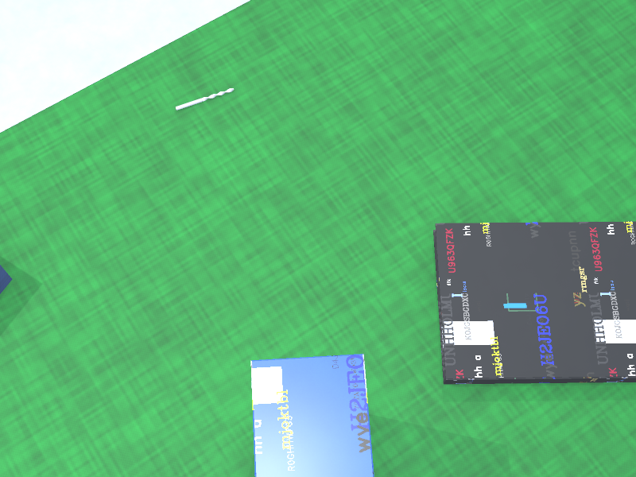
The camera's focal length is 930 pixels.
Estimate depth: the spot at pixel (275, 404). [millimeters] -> 551 mm from the camera.
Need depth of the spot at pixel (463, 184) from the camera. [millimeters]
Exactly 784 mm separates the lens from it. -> The depth is 784 mm.
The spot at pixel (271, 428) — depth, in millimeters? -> That's 545 mm.
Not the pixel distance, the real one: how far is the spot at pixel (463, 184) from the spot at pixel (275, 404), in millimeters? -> Straight line: 311 mm.
